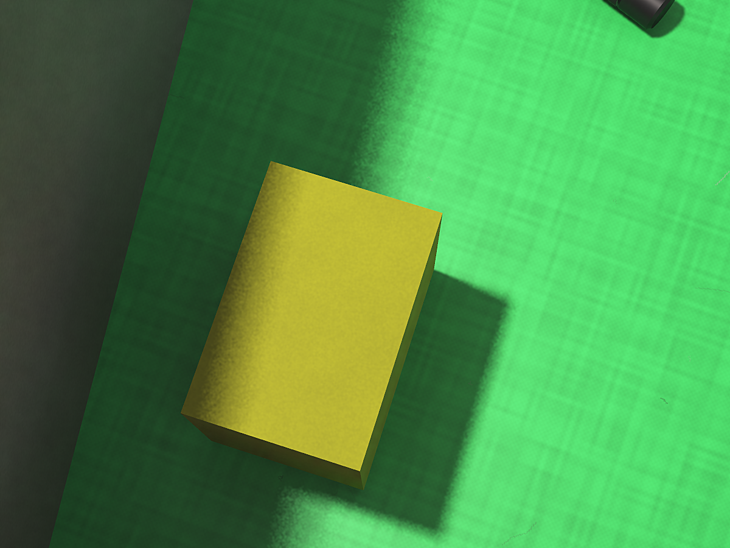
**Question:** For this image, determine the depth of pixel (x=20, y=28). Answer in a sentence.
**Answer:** Pixel (x=20, y=28) sits about 9.4 inches away.

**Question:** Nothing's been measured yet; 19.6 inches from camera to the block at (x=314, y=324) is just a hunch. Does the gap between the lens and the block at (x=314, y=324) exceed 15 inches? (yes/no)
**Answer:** no

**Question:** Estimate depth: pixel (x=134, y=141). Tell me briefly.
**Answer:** About 13.2 inches.

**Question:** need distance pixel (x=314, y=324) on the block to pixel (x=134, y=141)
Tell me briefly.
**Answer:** Somewhere around 3.2 inches.

